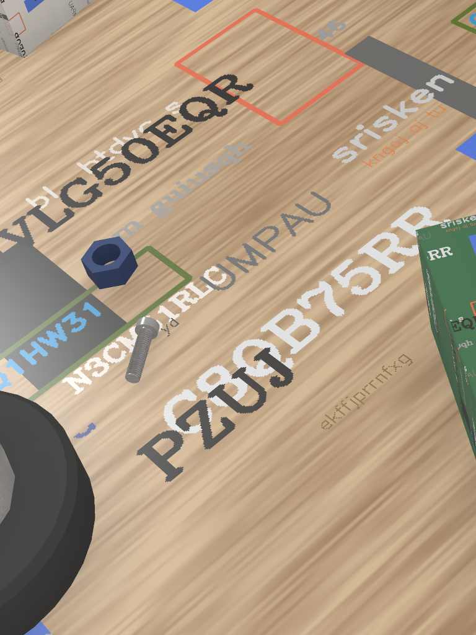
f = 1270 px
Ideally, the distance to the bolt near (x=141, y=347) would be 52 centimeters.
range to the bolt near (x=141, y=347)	66.4 centimeters
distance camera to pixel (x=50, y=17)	89 centimeters
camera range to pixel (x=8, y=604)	55.2 centimeters
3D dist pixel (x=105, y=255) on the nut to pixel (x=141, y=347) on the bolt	8.2 centimeters
